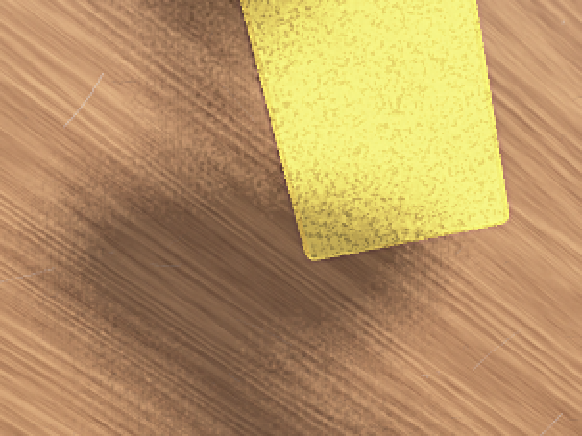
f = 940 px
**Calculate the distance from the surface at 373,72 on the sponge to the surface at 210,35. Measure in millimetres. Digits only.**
65

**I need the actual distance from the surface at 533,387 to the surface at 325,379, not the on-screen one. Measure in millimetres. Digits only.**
83

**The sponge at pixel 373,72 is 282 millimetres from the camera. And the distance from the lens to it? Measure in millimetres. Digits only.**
282

